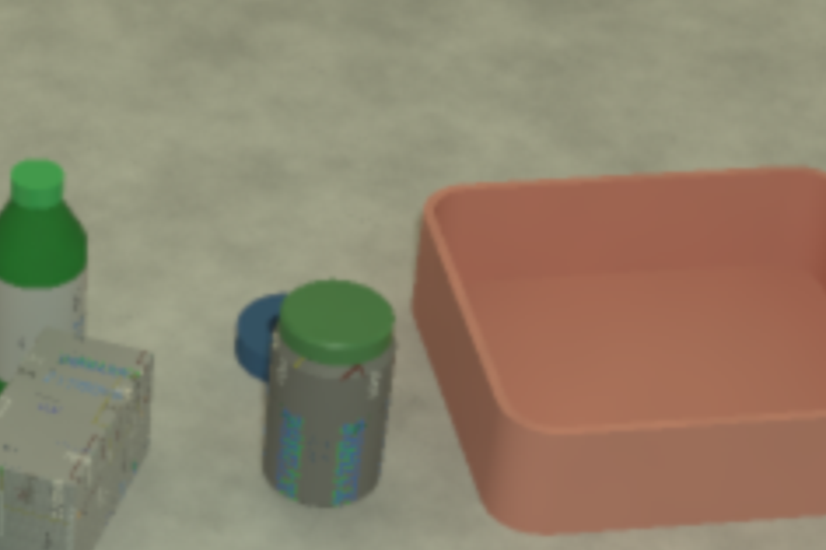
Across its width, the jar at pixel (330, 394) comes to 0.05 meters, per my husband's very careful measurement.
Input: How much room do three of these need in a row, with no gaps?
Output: That comes to 0.15 meters.
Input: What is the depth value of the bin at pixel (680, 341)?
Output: Depth: 1.29 meters.
